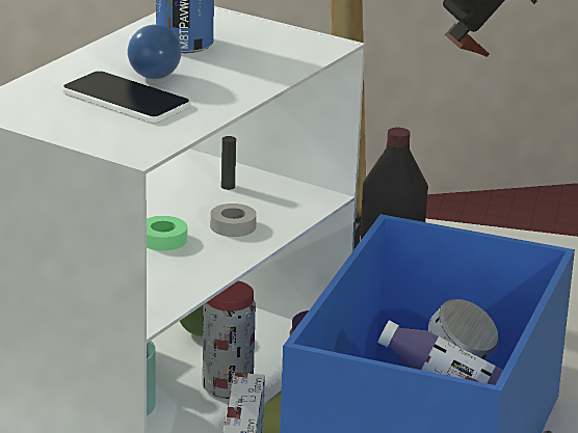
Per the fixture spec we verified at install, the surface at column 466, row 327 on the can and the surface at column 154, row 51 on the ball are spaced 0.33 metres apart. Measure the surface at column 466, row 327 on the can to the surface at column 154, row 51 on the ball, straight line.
Using the given value, 0.33 metres.
